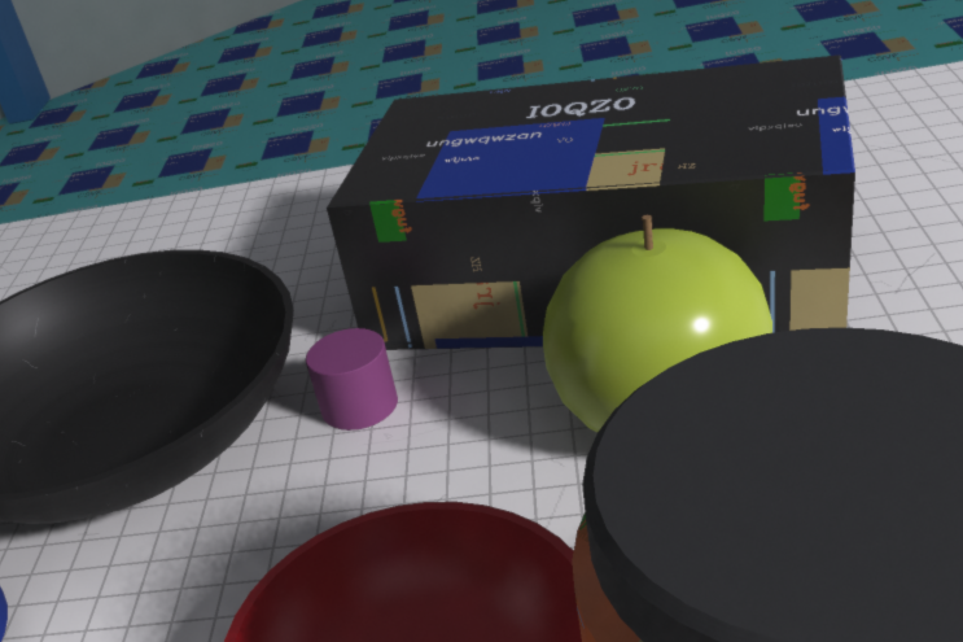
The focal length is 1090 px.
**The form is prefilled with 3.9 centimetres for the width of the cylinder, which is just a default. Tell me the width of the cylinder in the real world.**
That'd be about 2.7 centimetres.

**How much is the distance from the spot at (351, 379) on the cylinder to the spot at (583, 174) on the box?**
Somewhere around 10.4 centimetres.

